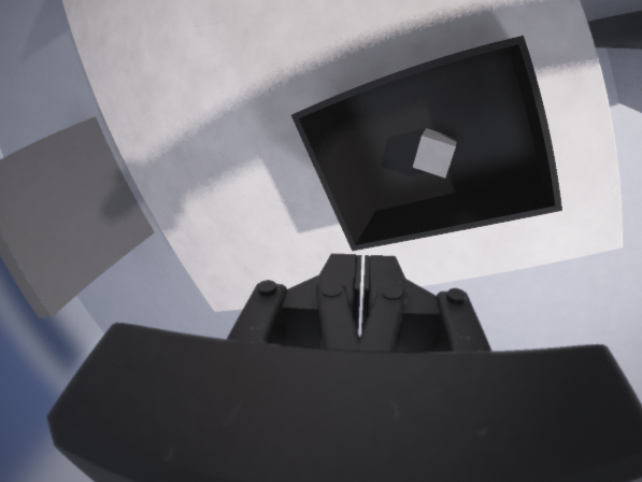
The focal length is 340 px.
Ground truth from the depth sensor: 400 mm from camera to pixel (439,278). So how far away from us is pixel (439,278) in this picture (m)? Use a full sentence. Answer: The camera sees pixel (439,278) at a depth of 0.4 metres.
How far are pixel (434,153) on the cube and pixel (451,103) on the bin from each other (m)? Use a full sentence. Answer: The segment joining pixel (434,153) on the cube and pixel (451,103) on the bin has a length of 0.055 metres.
